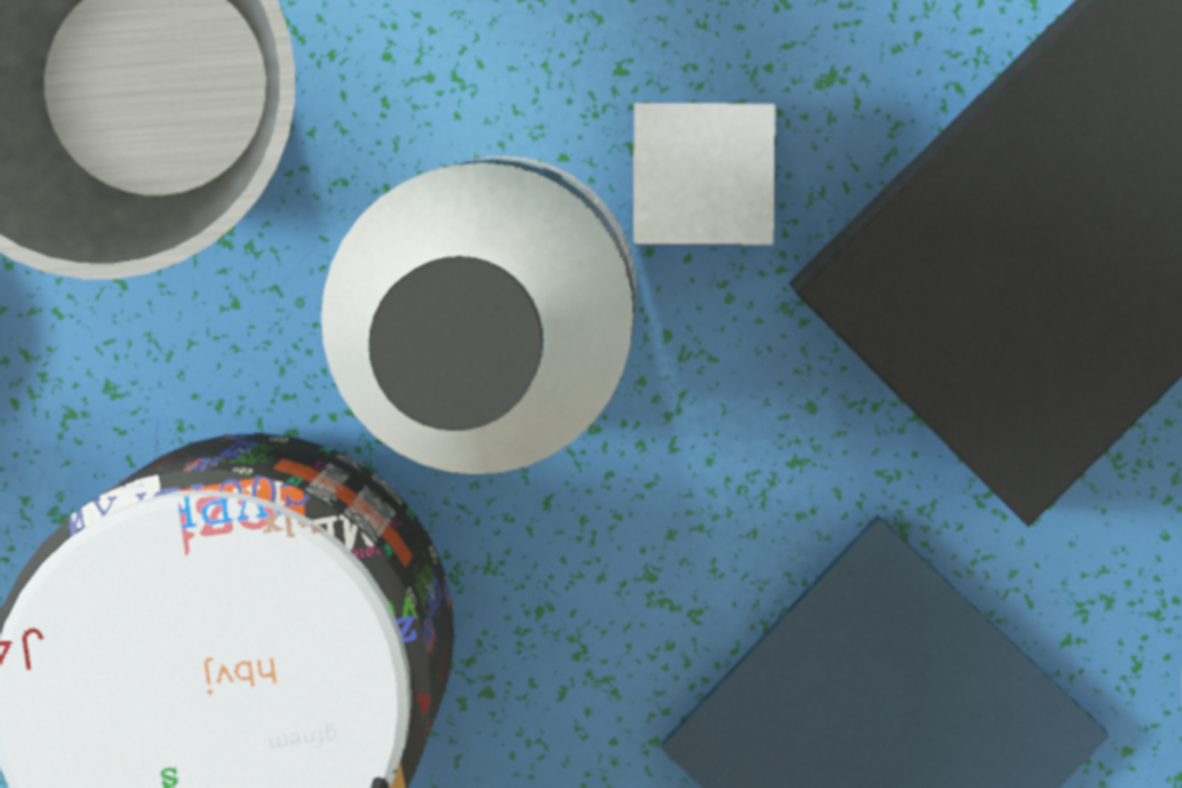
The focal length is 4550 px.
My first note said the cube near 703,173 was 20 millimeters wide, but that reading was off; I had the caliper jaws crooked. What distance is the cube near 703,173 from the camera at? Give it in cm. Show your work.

Real span ~ 3.0 cm
Endpoints: (634, 173), (772, 173)
Span in pixels = 772 - 634 = 138 px
Depth = focal length * real span / span in pixels = 4550 * 3.0 / 138 = 98.9 cm
